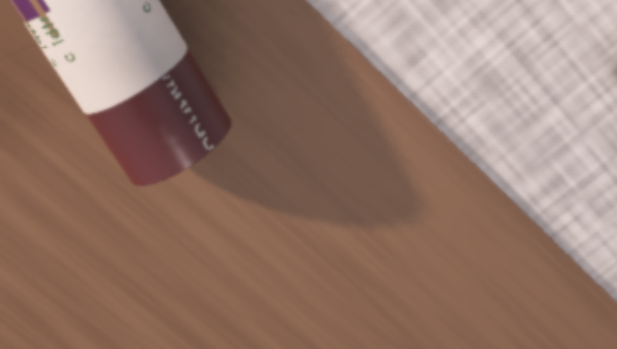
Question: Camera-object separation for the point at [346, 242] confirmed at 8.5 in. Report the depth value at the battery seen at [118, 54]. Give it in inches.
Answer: approximately 6.6 in

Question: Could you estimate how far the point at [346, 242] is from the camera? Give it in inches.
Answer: 8.5 in

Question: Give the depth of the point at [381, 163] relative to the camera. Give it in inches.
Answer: approximately 8.2 in

